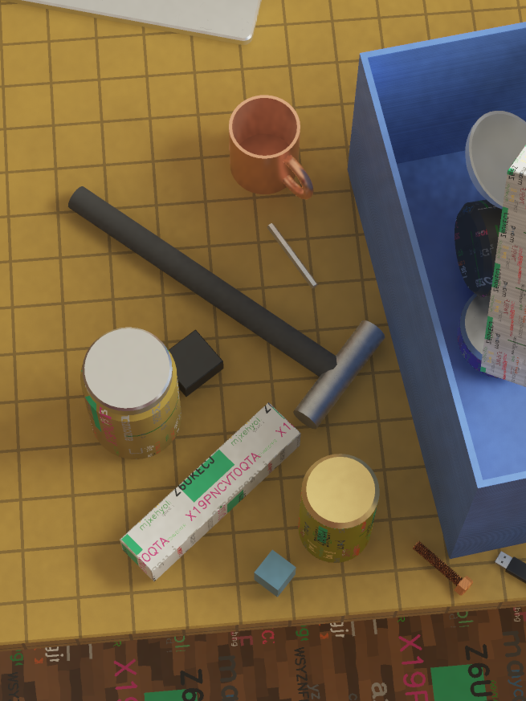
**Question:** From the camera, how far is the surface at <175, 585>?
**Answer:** 161 centimetres.

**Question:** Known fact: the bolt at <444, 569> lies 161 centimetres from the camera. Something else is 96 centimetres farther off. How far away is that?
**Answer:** It works out to 257 centimetres.

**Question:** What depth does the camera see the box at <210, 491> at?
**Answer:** The depth is 161 centimetres.

